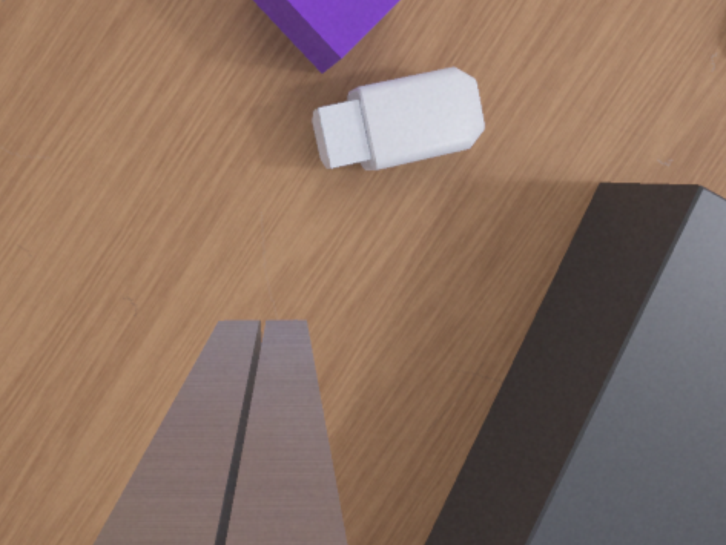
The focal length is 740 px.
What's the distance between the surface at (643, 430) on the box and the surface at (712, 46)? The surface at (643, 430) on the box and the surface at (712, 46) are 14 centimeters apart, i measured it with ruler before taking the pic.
Using the given value, 14 centimeters.

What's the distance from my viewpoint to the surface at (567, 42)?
25.4 centimeters from the camera.

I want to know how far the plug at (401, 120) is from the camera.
The depth is 22.4 centimeters.

